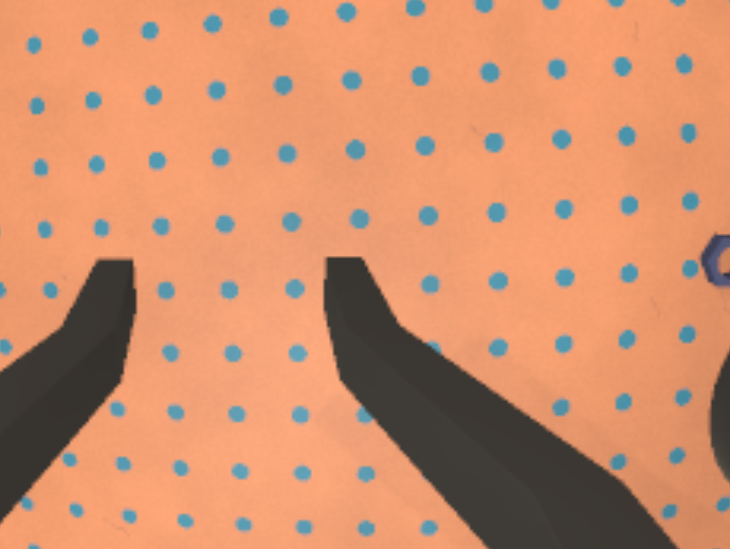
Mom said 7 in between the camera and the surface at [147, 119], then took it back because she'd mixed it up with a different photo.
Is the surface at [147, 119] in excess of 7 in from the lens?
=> Nope.
